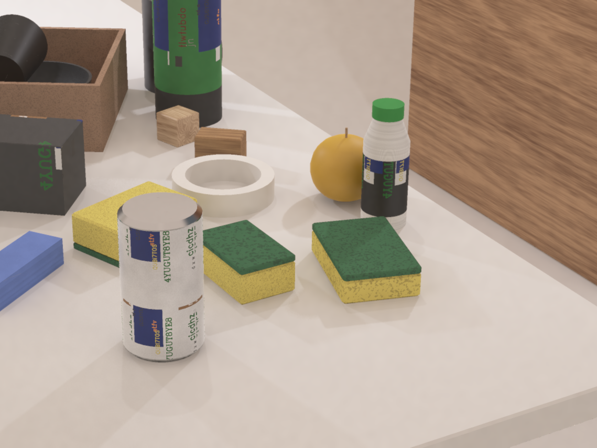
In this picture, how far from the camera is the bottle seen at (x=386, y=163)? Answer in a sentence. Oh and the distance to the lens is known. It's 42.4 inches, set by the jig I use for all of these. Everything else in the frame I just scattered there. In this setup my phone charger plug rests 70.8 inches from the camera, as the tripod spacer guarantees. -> Seen from the camera, the bottle seen at (x=386, y=163) lies at a depth of 42.4 inches.
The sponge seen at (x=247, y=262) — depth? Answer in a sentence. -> The camera depth at the sponge seen at (x=247, y=262) is 38.8 inches.
